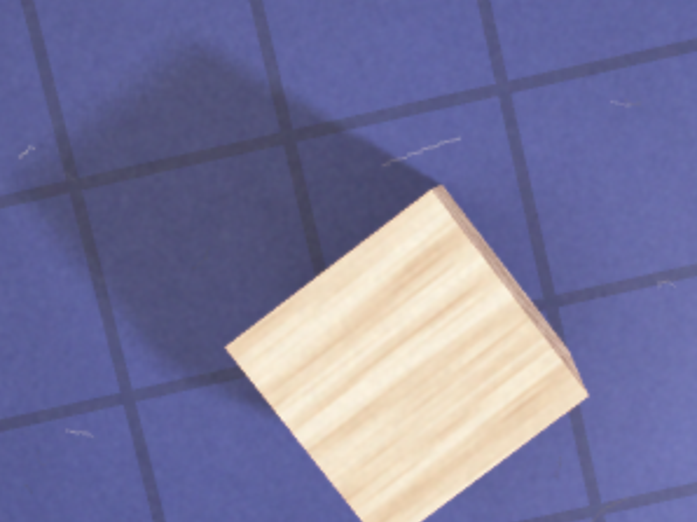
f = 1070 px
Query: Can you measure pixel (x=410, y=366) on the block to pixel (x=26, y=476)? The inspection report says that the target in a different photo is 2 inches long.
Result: 4.7 inches
